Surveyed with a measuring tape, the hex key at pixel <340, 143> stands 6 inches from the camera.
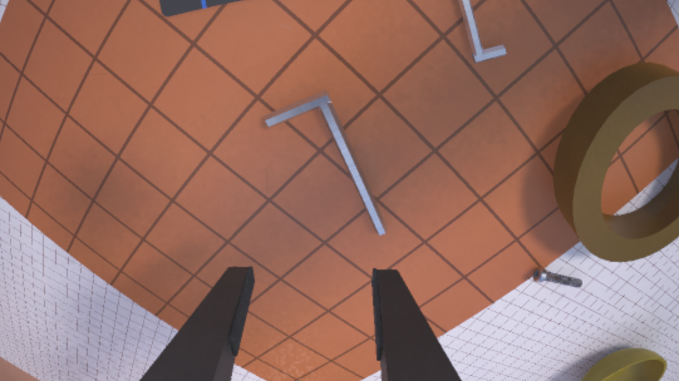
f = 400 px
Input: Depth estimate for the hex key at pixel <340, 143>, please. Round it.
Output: 6 inches from the camera.
